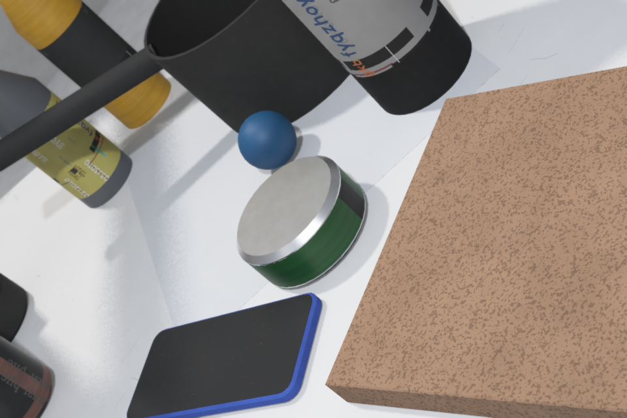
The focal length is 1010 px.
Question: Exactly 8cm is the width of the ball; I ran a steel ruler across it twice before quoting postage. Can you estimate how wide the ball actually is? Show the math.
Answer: True size ≈ 8.0 cm, as given
No estimate is needed, so the answer is 8.0 cm.
